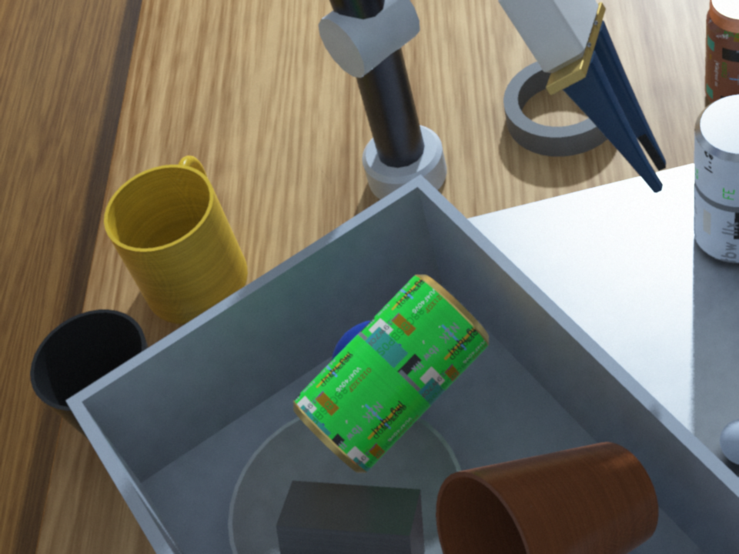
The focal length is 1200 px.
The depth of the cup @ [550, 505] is 0.65 meters.
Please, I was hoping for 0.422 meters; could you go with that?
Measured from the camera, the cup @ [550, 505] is 0.65 meters away.
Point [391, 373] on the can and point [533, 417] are 0.173 meters apart.
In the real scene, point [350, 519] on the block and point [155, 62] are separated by 0.634 meters, point to point.
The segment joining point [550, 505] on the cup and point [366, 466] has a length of 0.149 meters.
